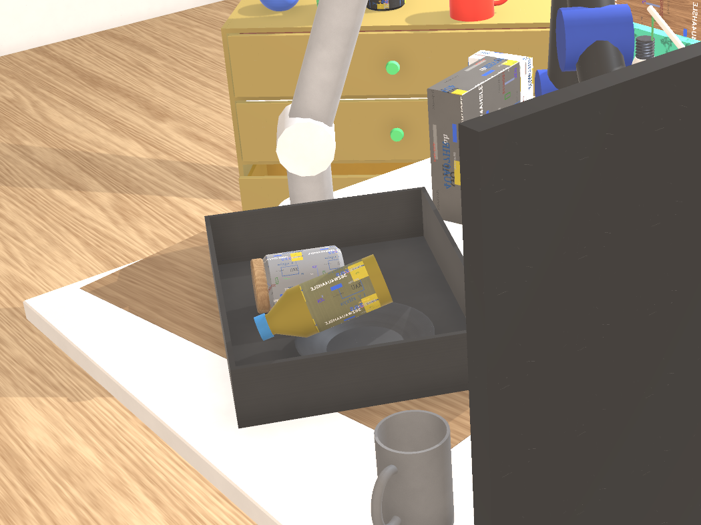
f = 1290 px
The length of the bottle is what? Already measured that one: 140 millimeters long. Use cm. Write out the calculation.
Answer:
Real size ≈ 14.0 cm (as stated)
Answer: 14.0 cm
